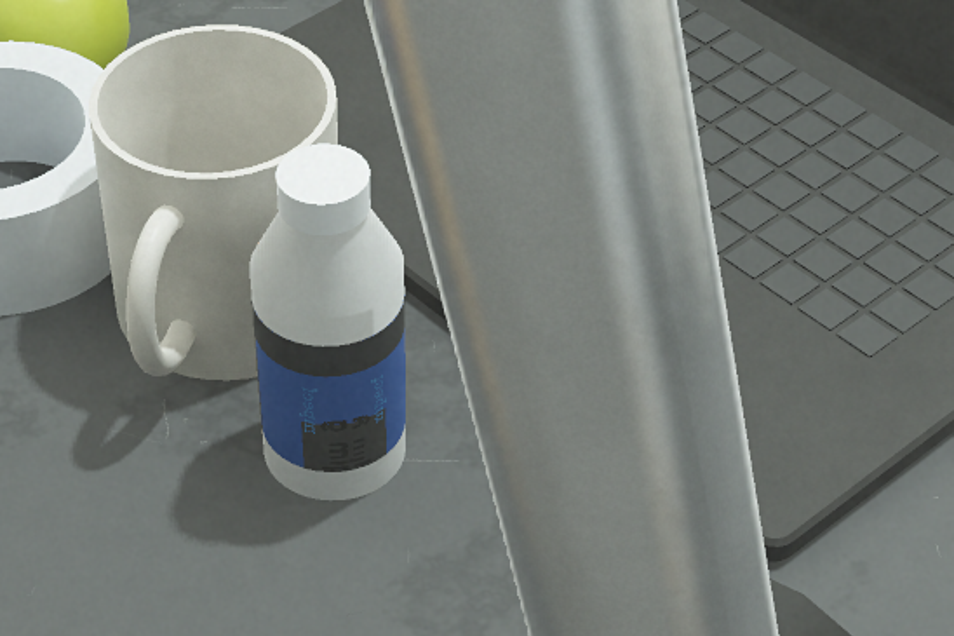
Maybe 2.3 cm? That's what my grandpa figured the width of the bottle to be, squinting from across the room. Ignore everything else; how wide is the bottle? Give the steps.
Depth ≈ 72.1 cm
Endpoints: (255, 325), (404, 319)
Size in the image = √((404 - 255)² + (325 - 319)²) = 149 px
Focal length ≈ 2160 px
True size = depth × size in the image / focal length = 72.1 × 149 / 2160 = 5.0 cm
